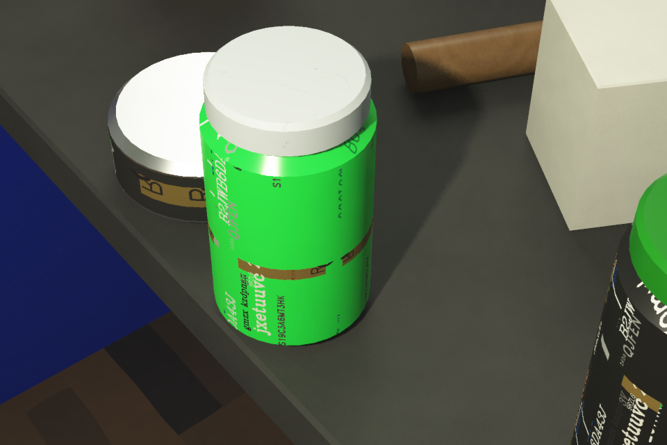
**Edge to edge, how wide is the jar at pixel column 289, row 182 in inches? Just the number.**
2.4

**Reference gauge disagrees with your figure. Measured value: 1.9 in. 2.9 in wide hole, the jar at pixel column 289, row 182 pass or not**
Yes

